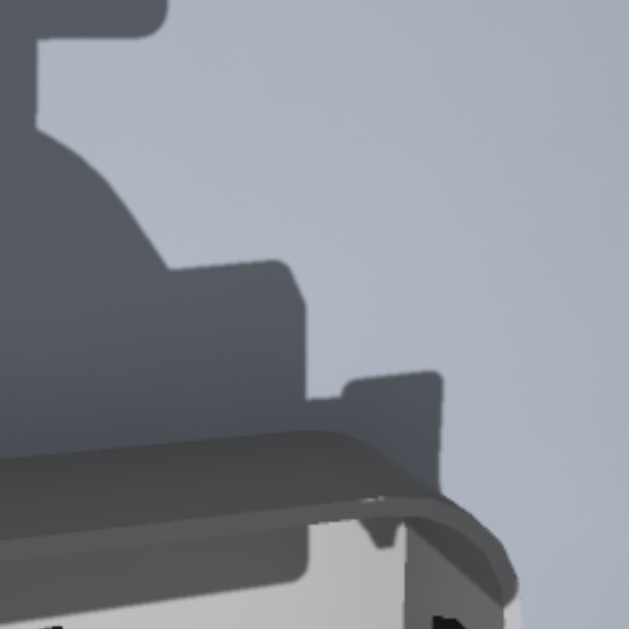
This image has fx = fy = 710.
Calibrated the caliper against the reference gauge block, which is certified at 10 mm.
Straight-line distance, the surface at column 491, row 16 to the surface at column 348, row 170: 49 mm.
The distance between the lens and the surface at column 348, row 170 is 183 mm.
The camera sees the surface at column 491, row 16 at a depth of 190 mm.
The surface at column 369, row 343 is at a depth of 189 mm.
